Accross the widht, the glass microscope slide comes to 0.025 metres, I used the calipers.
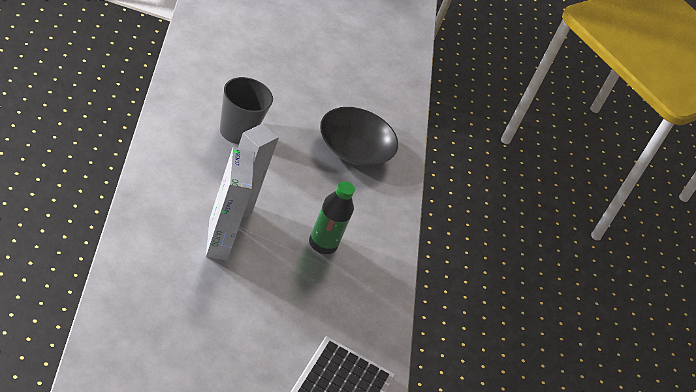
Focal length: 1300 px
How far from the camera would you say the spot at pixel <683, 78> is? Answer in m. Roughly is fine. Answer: around 3.2 metres
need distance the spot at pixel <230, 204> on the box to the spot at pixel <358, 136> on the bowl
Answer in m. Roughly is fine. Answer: around 0.5 metres
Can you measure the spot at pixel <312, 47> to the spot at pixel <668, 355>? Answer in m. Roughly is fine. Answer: around 1.2 metres
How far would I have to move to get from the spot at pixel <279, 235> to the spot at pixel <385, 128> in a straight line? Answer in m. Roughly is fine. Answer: around 0.4 metres
